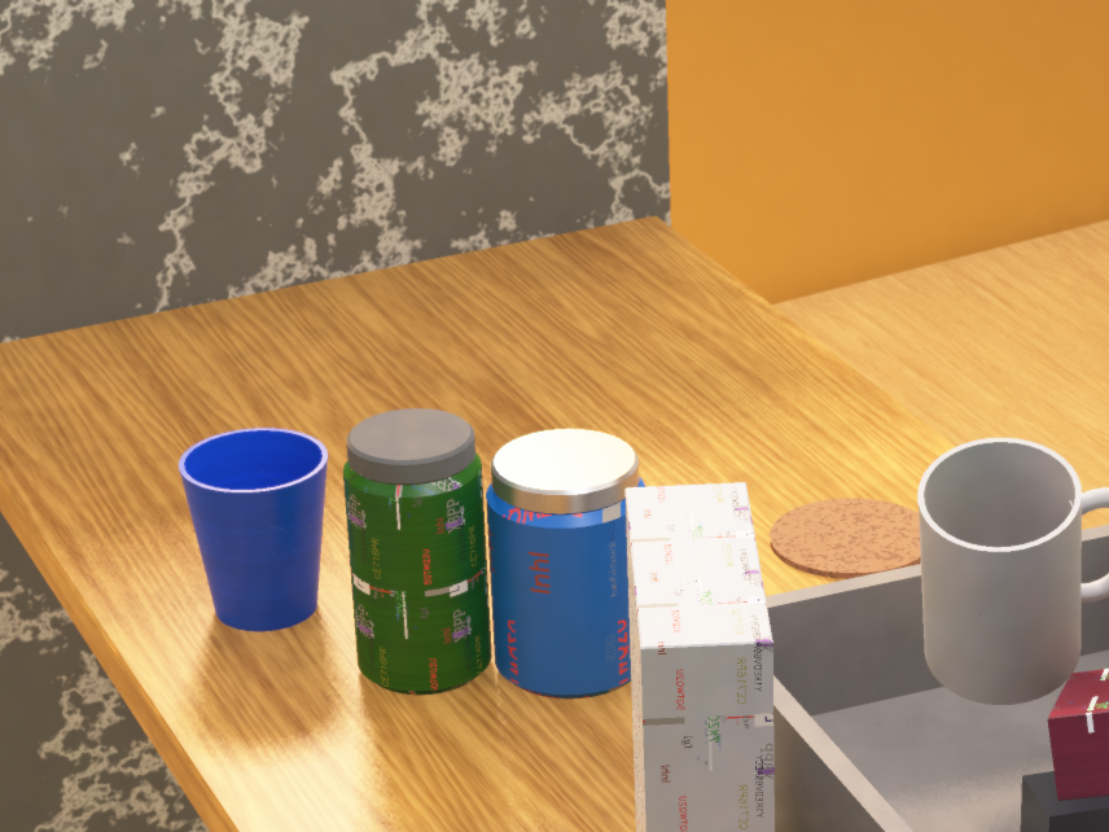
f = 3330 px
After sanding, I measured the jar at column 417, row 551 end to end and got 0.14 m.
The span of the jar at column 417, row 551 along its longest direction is 0.14 m.
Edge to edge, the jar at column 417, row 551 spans 0.07 m.
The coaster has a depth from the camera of 1.77 m.
